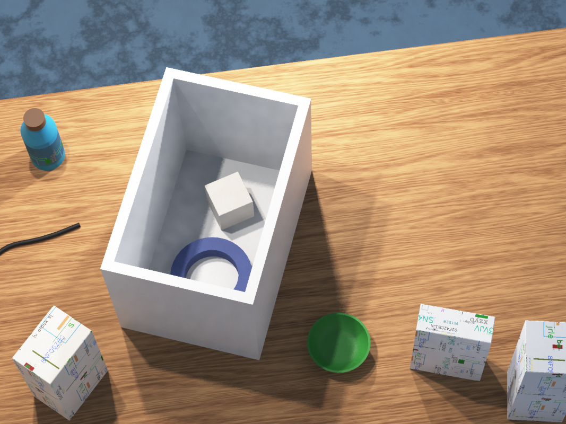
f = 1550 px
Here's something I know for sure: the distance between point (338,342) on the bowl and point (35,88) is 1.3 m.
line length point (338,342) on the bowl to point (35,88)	1.3 m
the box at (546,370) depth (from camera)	1.91 m
